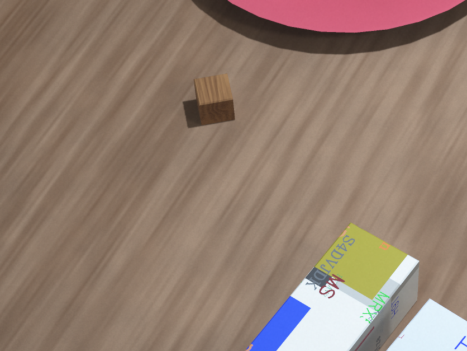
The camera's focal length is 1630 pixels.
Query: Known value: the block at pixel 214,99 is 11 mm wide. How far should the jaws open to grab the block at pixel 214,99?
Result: 11 mm
